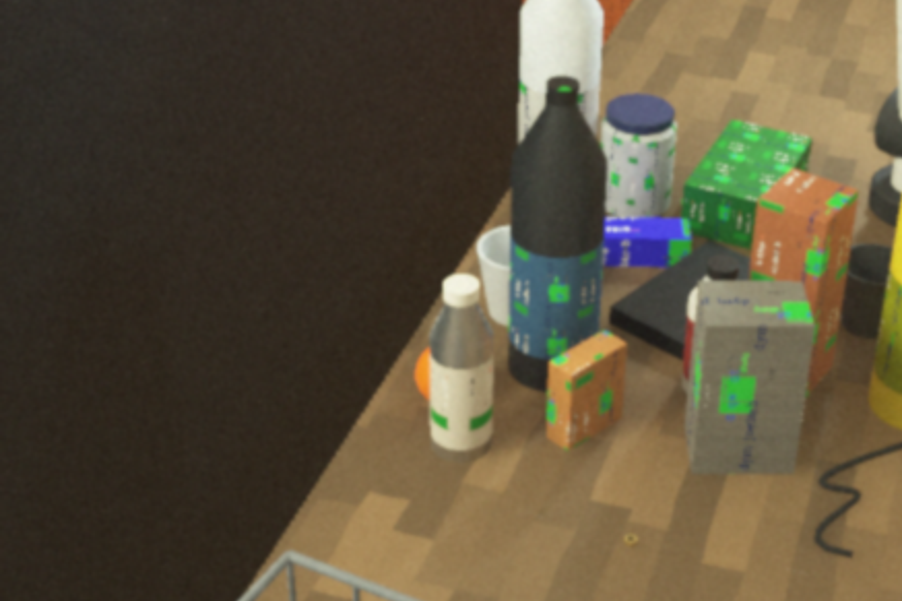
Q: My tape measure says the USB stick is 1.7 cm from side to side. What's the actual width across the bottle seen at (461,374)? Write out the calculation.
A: Distance from the camera ≈ 136.5 cm
Opposite edges: (430, 368), (492, 368)
Size in the image = 492 - 430 = 62 px
Focal length ≈ 1560 px
Real size = distance from the camera × size in the image / focal length = 136.5 × 62 / 1560 = 5.4 cm
